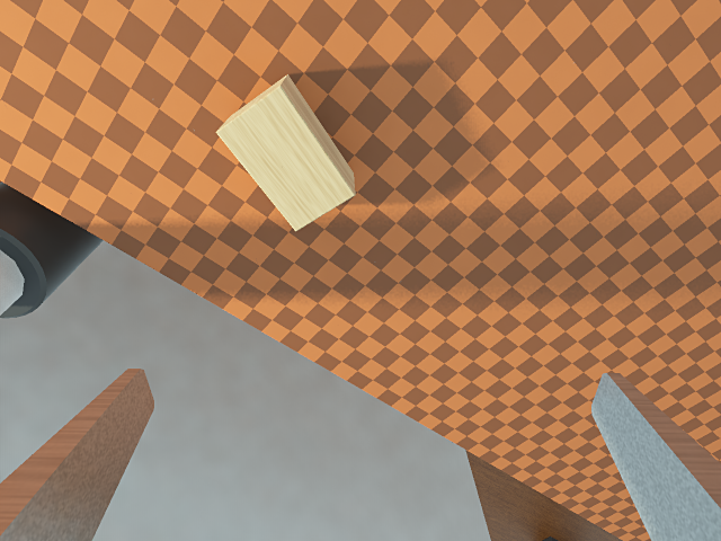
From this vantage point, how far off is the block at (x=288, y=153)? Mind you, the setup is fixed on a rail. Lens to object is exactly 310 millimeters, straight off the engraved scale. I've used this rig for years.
310 millimeters
